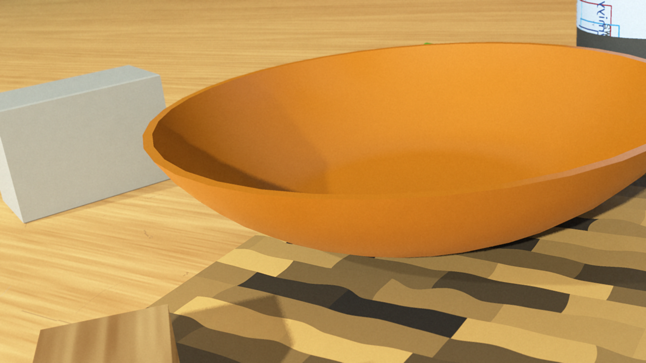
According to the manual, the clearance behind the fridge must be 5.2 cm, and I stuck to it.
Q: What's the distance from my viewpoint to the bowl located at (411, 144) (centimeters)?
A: approx. 30.1 cm
